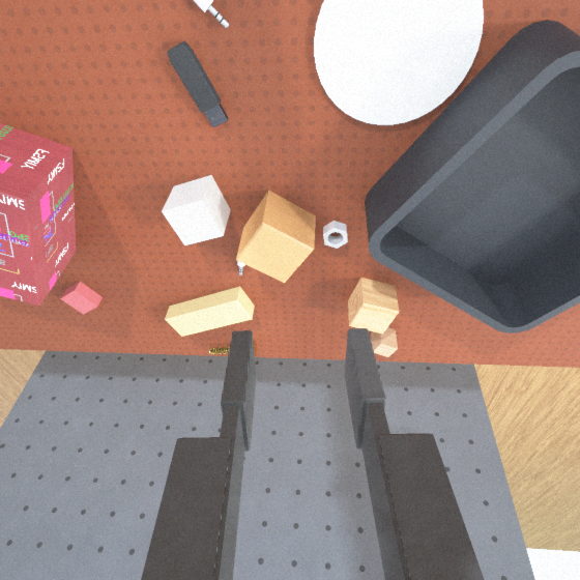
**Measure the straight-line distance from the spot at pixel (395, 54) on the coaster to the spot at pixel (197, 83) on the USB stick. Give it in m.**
0.124 m

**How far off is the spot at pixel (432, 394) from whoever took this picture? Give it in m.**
0.787 m

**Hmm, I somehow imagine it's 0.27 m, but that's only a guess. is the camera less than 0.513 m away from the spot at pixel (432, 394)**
No

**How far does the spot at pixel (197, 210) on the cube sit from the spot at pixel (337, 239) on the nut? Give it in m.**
0.12 m

